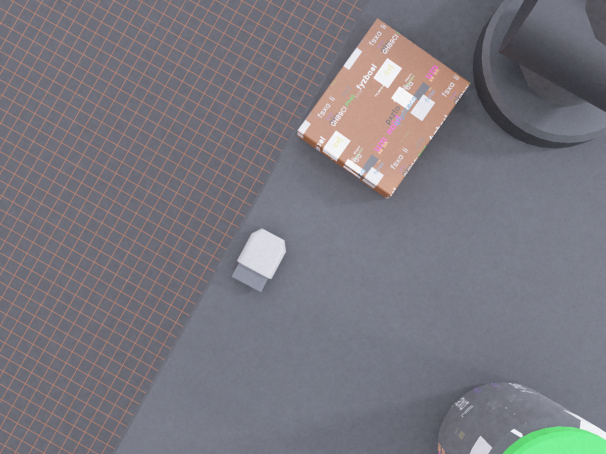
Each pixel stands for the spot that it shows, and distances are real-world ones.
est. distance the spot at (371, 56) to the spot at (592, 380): 255 mm.
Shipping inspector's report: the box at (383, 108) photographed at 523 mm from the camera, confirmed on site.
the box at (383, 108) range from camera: 523 mm.
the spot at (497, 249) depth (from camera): 546 mm.
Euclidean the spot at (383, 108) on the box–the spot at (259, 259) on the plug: 124 mm.
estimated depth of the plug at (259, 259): 533 mm.
